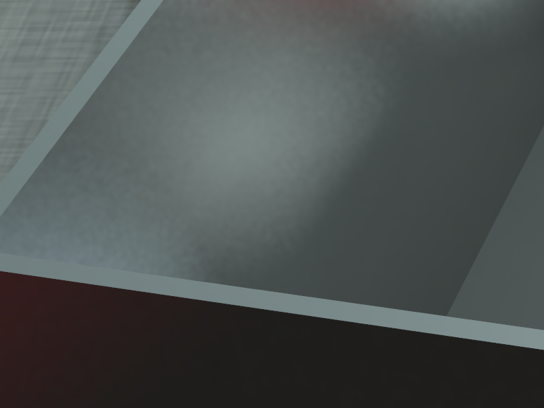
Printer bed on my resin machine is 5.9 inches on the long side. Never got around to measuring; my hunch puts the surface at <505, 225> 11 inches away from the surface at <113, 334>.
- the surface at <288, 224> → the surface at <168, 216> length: 3.1 inches
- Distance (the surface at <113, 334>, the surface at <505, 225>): 14.3 inches
